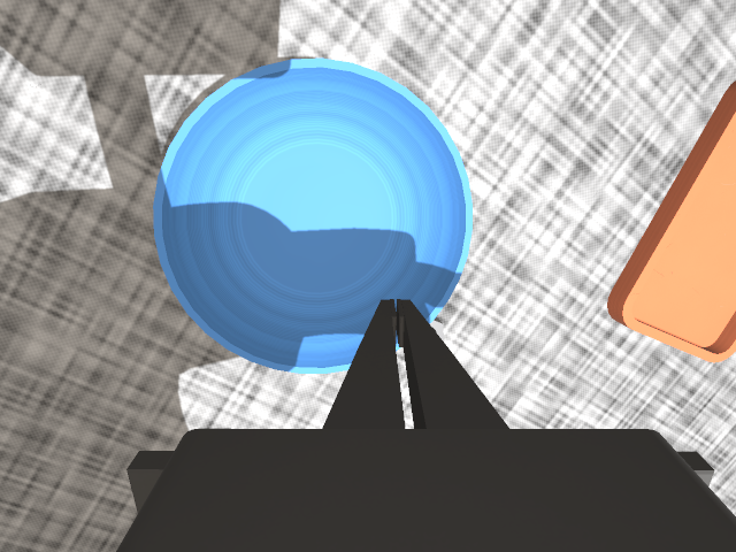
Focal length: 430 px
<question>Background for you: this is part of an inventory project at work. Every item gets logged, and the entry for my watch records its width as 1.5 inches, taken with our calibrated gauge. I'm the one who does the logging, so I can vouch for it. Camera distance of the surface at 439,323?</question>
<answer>That's 8.5 inches.</answer>
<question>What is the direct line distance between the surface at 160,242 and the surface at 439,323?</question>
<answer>Somewhere around 5.2 inches.</answer>
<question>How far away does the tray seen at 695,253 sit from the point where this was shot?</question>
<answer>I'd estimate 9.4 inches.</answer>
